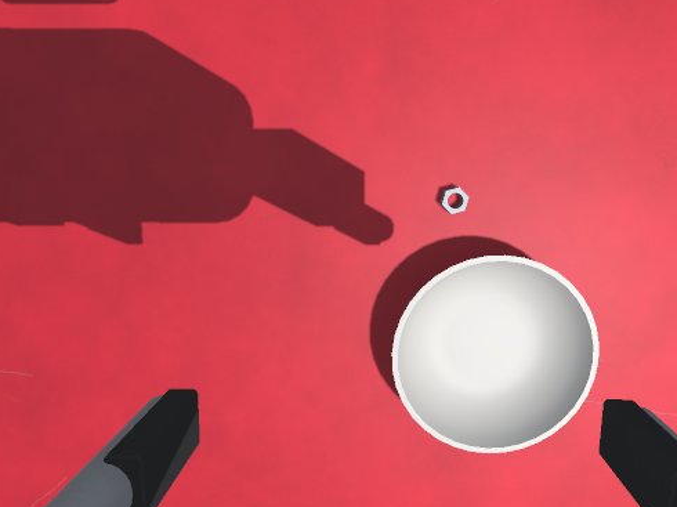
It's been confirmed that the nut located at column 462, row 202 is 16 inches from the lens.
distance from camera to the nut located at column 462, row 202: 16 inches
